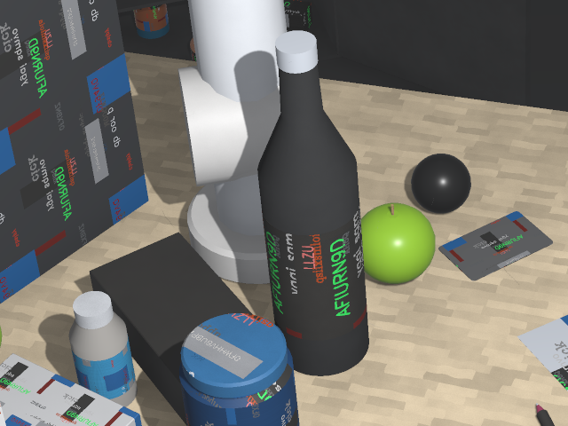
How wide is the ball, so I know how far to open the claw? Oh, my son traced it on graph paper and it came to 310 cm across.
310 cm can't be right. It looks like about 5 cm.
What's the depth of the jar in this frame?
130 cm
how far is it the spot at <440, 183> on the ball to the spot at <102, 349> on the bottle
35 cm
